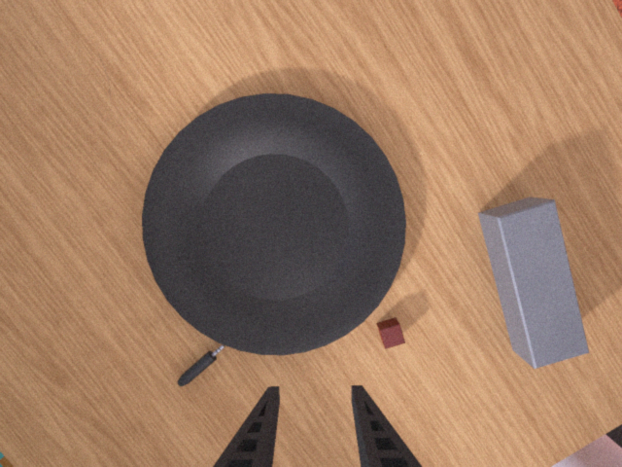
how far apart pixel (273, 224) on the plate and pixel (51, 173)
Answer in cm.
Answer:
Roughly 19.1 centimetres.
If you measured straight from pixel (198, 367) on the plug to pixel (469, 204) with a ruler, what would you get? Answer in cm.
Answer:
Roughly 27.5 centimetres.
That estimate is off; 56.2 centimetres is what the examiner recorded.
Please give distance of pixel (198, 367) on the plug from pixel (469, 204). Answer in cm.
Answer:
56.2 centimetres.
